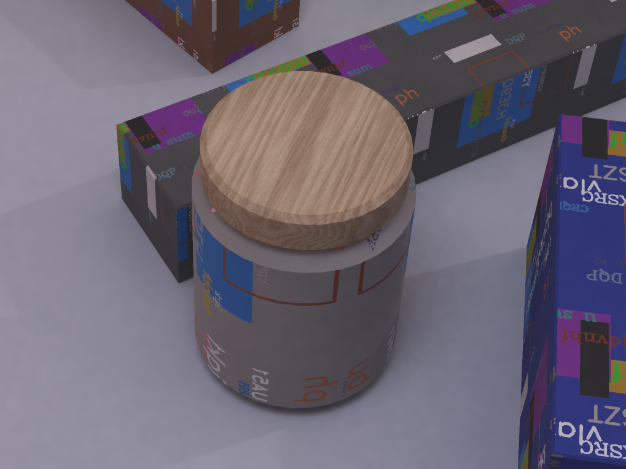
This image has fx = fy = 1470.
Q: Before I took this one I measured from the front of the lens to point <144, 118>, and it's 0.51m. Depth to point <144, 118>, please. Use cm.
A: 51 cm.
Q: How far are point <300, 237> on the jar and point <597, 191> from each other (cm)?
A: 10.3 cm.
